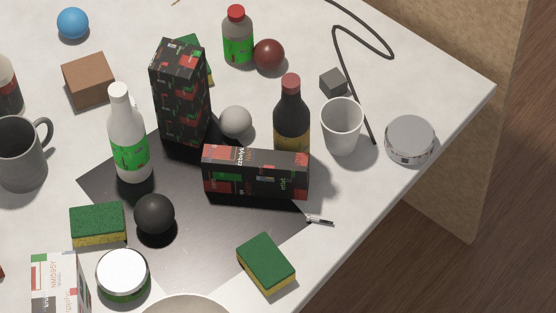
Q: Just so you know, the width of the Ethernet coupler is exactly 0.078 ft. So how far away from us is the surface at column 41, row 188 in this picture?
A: 6.9 ft
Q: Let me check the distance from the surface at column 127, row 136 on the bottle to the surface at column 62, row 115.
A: 0.8 ft
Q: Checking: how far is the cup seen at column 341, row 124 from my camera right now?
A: 7 ft
